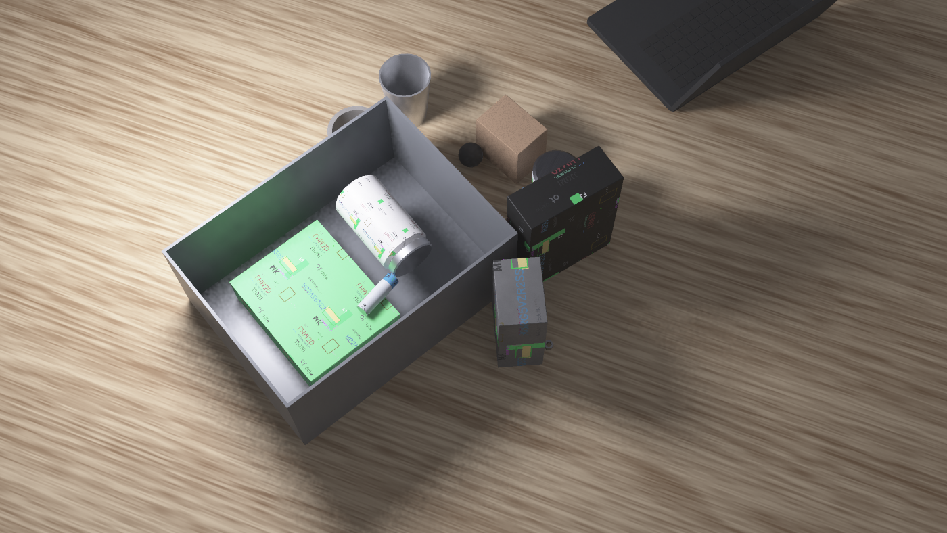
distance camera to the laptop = 1.96 m
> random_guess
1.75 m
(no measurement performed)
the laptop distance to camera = 1.96 m
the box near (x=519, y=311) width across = 0.07 m
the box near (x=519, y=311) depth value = 1.59 m
